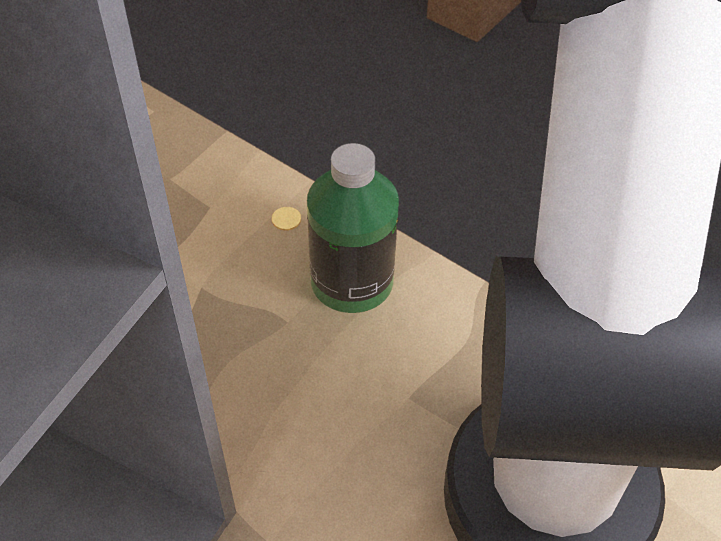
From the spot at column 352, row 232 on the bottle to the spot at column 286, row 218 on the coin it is 5.6 in.
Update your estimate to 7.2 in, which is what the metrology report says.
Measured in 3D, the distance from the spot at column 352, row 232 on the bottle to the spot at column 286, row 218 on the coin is 7.2 in.
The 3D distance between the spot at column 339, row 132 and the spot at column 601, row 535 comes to 66.2 in.
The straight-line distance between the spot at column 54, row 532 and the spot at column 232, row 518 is 5.7 in.
